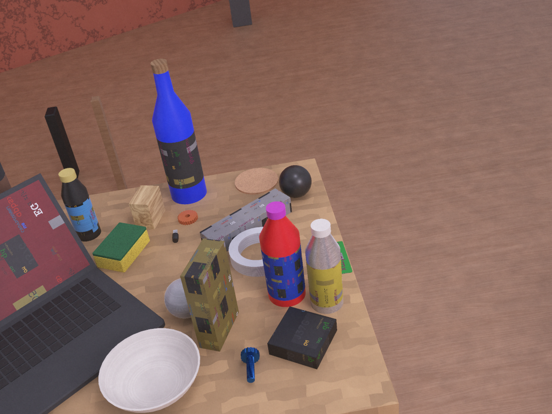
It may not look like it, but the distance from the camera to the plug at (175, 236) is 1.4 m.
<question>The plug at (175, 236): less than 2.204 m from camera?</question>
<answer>Yes.</answer>
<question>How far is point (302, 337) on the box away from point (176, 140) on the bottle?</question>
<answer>0.552 m.</answer>
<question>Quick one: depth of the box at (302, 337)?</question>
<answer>1.109 m.</answer>
